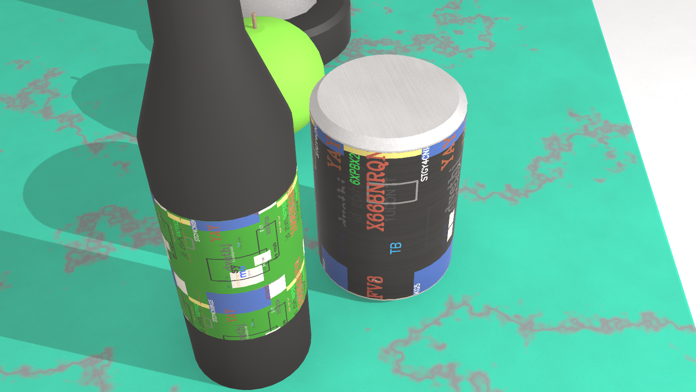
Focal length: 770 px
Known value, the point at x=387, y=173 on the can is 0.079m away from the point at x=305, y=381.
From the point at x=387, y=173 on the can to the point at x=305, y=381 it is 0.079m.
